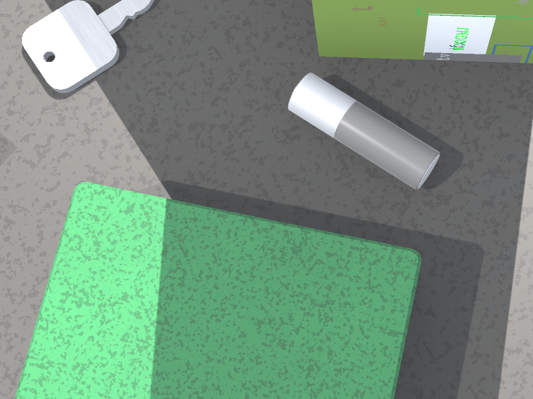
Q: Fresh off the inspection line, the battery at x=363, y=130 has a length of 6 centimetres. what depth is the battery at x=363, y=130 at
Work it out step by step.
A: Actual span ~ 6.0 cm (from the question)
Opposite edges: (295, 88), (430, 172)
Span in pixels = sqrt((430 - 295)**2 + (172 - 88)**2) = 159 px
Focal length ~ 1050 px
Depth = focal length * actual span / span in pixels = 1050 * 6.0 / 159 = 39.6 cm
